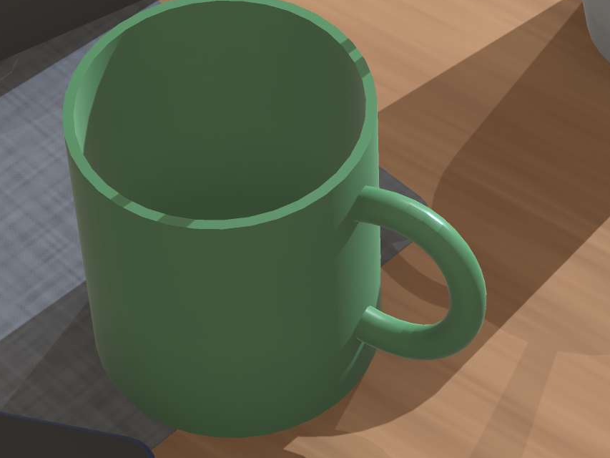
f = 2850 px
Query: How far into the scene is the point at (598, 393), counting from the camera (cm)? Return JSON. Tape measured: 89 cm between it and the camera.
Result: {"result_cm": 89}
